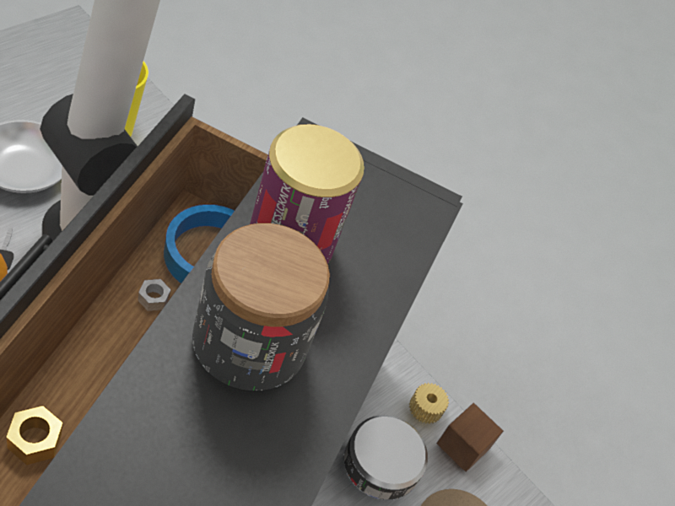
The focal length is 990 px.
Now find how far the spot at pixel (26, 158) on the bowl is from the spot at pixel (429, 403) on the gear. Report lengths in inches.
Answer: 22.2
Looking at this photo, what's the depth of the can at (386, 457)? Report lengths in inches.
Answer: 40.5
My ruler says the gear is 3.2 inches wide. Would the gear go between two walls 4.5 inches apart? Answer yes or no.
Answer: yes
